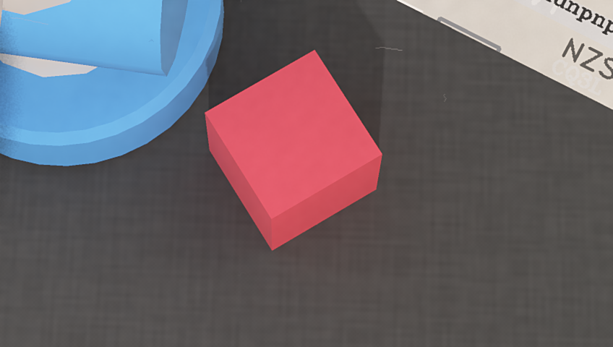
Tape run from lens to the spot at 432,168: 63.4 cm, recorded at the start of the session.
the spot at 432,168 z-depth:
63.4 cm.
